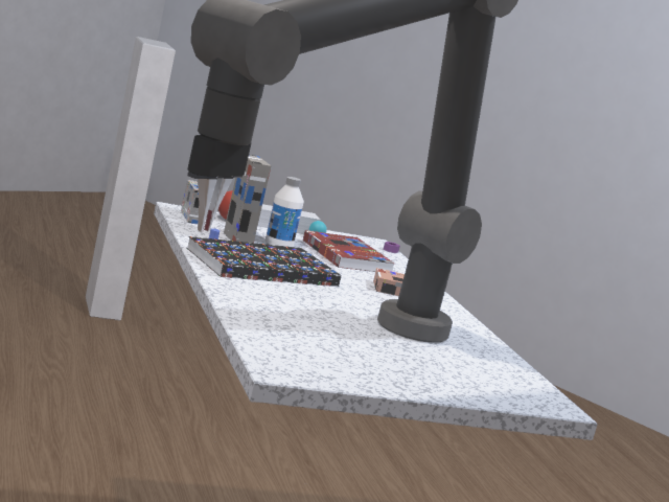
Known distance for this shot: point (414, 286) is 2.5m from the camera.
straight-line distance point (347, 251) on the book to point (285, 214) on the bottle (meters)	0.2
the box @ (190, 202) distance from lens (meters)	3.1
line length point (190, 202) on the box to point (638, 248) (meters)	3.4
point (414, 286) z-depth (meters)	2.5
